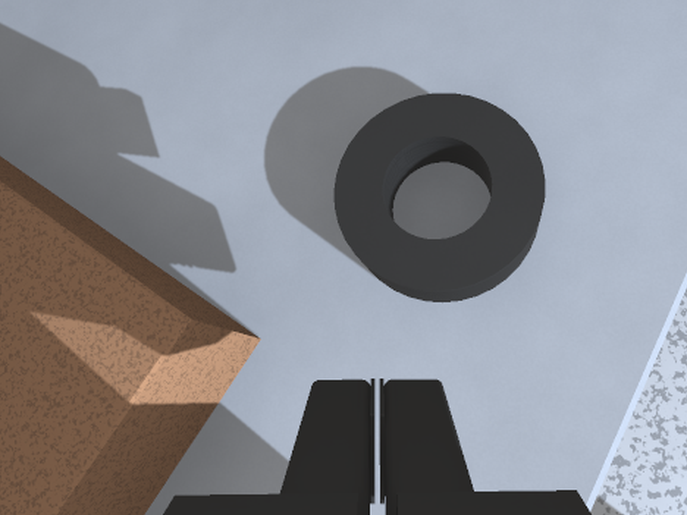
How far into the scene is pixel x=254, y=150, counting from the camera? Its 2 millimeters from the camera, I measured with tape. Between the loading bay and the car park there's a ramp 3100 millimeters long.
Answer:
I think there's been a mix-up: it looks like 202 millimeters, not 2 millimeters.
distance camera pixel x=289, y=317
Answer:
~183 millimeters
